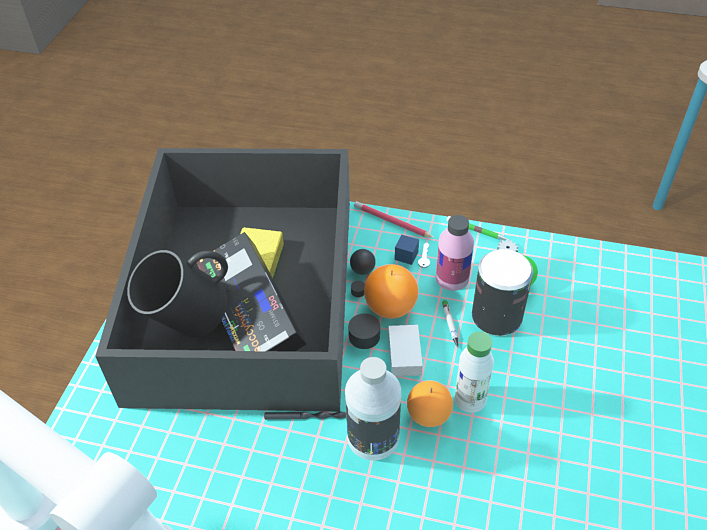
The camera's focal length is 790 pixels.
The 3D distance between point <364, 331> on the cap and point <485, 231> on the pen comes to 287 millimetres.
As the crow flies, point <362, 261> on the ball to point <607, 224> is 1226 millimetres.
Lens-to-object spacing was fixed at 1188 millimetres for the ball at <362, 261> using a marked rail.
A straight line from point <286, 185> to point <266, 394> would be 389 millimetres long.
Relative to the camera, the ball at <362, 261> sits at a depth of 1188 millimetres.
